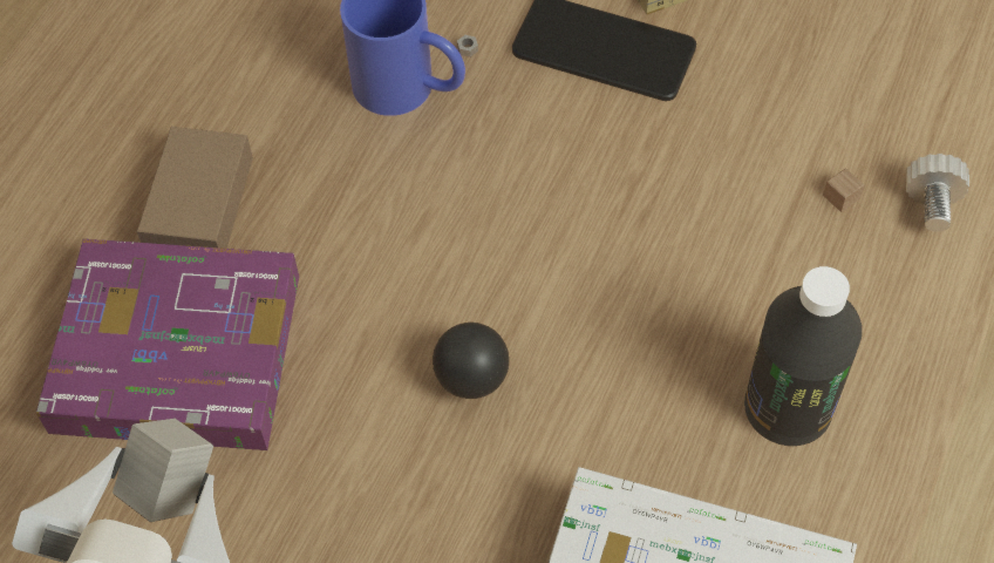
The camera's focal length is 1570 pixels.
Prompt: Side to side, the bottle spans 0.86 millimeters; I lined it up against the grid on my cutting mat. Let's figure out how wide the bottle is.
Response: That 0.86 millimeters doesn't fit this picture. I'd estimate 62 millimeters.

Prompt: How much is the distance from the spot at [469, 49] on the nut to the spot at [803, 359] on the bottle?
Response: Around 446 millimeters.

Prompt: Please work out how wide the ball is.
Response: Around 55 millimeters.

